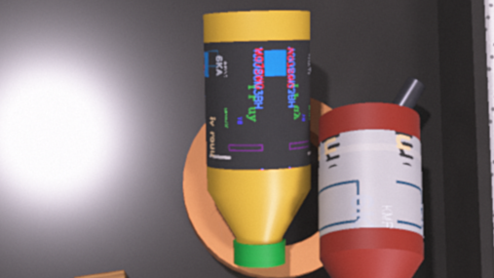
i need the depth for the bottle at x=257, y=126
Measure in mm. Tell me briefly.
Relative to the camera, the bottle at x=257, y=126 sits at a depth of 532mm.
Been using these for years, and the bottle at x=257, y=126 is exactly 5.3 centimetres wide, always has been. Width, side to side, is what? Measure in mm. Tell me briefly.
Edge to edge, the bottle at x=257, y=126 spans 53mm.
